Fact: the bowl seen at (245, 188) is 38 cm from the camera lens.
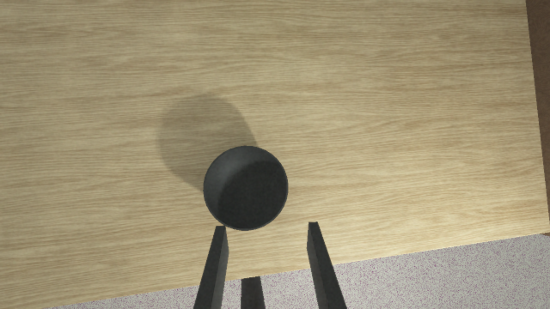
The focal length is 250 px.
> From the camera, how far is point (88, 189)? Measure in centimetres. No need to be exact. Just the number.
35
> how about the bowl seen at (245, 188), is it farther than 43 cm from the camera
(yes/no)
no
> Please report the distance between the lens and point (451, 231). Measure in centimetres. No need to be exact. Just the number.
43
